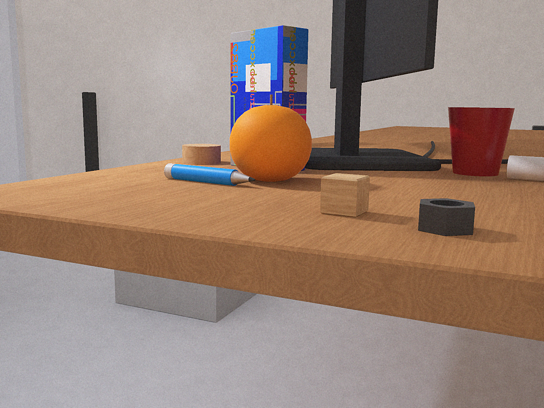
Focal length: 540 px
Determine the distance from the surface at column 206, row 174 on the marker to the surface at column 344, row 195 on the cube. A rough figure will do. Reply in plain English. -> Going straight from the surface at column 206, row 174 on the marker to the surface at column 344, row 195 on the cube covers 18 centimetres.
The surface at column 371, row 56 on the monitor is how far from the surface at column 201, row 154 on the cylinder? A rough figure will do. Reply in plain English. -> The straight-line distance between the surface at column 201, row 154 on the cylinder and the surface at column 371, row 56 on the monitor is 24 centimetres.
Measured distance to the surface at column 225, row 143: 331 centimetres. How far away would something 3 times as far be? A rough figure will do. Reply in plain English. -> That comes to 993 centimetres.
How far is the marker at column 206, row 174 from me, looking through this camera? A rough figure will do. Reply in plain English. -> The camera is separated from the marker at column 206, row 174 by 52 centimetres.
